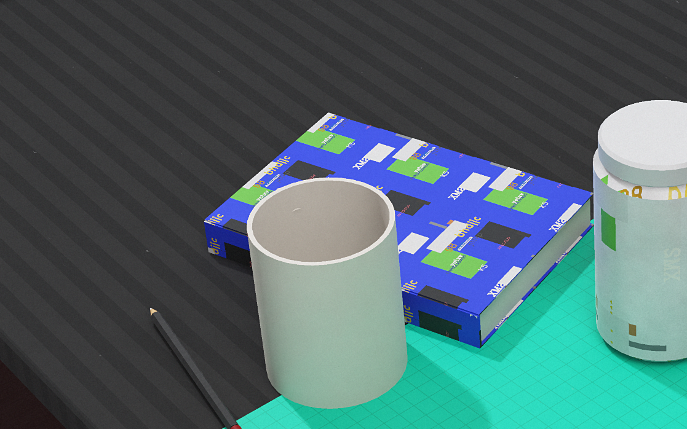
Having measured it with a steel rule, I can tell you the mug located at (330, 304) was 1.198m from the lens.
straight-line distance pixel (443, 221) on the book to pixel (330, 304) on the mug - 0.168m
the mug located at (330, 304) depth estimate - 1.198m
